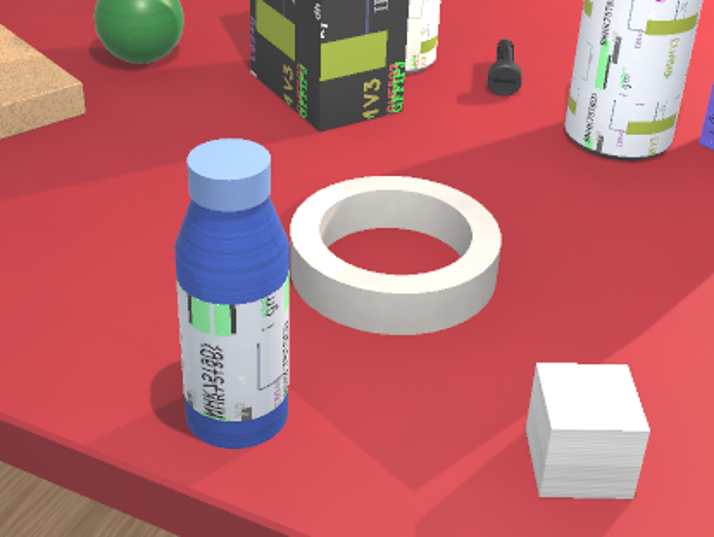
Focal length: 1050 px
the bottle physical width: 4.1 centimeters
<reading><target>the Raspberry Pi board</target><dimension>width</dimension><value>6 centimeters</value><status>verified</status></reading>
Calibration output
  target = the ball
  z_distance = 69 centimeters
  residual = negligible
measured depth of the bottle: 38.3 centimeters
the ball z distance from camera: 69 centimeters
